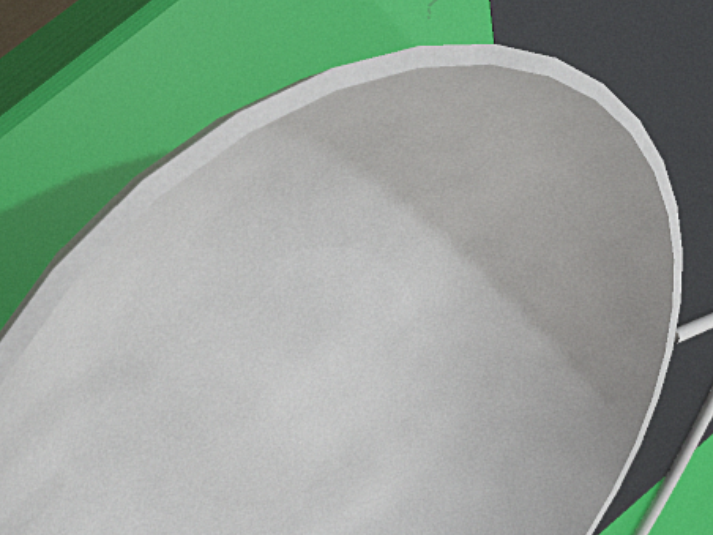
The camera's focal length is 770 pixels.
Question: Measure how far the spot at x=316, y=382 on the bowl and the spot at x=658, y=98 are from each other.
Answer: roughly 12.9 centimeters

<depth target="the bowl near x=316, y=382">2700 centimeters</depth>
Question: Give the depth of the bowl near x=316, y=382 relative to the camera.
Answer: 2700 centimeters can't be right. It looks like about 18 centimeters.

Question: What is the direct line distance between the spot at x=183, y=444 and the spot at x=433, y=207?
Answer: roughly 7.5 centimeters

